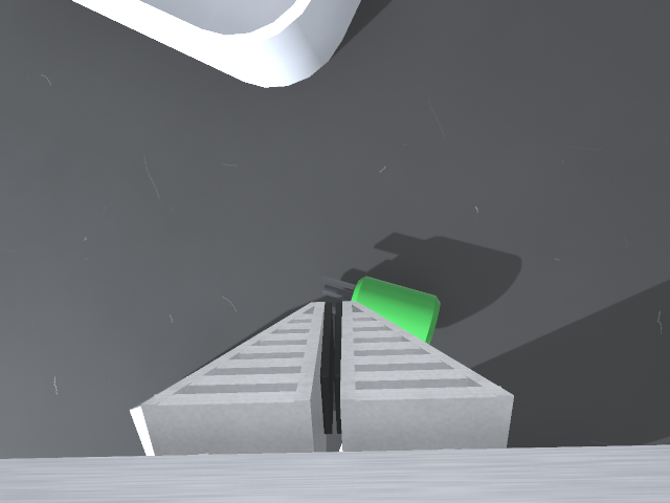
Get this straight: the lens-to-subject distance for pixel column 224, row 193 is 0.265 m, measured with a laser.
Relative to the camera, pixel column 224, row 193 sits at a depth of 0.265 m.
